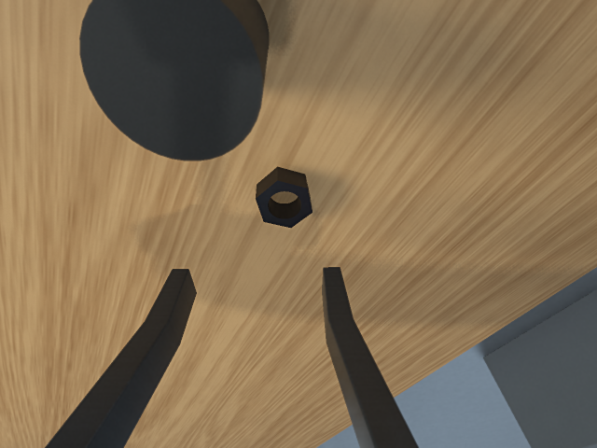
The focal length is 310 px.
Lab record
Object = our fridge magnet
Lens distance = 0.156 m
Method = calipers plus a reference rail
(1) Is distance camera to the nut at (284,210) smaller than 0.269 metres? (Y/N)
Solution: Y
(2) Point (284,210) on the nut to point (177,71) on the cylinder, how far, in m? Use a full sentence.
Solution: Between point (284,210) on the nut and point (177,71) on the cylinder, the distance is 0.128 metres.
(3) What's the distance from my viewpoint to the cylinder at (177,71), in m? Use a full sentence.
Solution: The distance from the camera to the cylinder at (177,71) is 0.08 metres.
